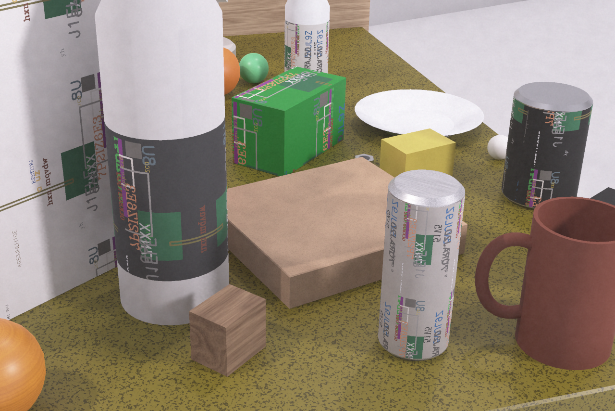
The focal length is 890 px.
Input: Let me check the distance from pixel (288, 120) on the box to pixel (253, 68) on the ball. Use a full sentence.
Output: Taking depth into account, pixel (288, 120) on the box and pixel (253, 68) on the ball are 27.7 cm apart.
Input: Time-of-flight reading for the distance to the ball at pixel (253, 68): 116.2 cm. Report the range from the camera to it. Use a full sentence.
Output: In camera coordinates, the ball at pixel (253, 68) has a depth of 116.2 cm.
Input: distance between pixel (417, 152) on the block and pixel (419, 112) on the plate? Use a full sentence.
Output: From pixel (417, 152) on the block to pixel (419, 112) on the plate it is 22.8 cm.
